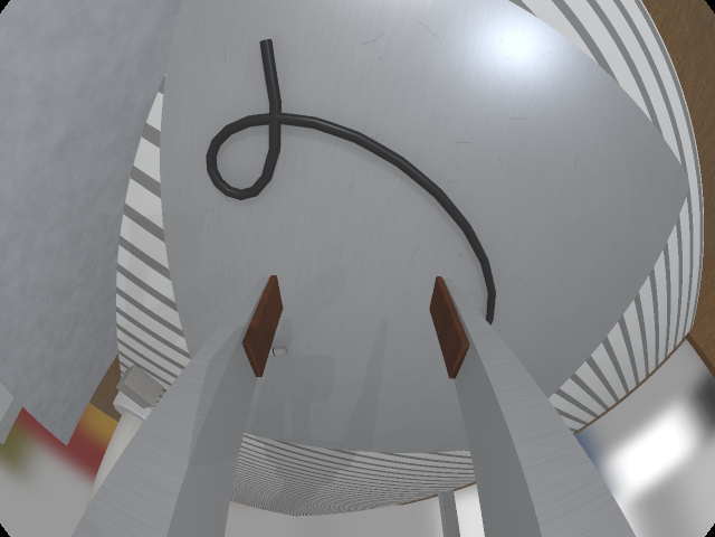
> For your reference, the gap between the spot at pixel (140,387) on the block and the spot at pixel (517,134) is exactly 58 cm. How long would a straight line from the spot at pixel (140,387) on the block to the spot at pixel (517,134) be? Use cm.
58 cm
